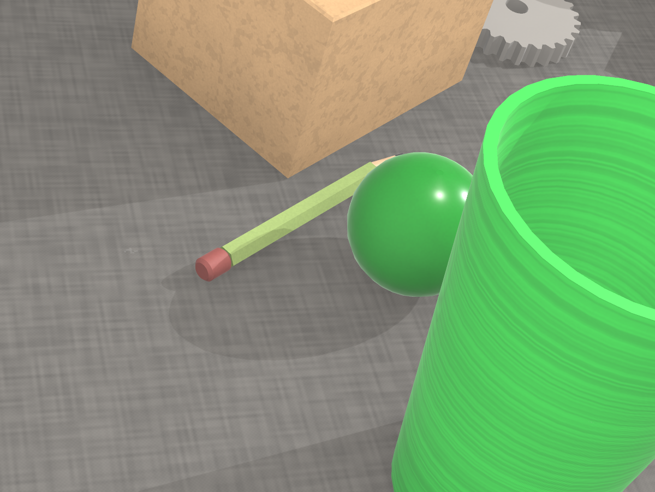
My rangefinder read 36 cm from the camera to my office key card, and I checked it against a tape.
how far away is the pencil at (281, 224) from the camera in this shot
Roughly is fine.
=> I'd estimate 38 cm.
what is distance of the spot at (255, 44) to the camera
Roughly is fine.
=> 39 cm or so.
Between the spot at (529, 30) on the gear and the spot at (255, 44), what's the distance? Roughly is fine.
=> Close to 14 cm.
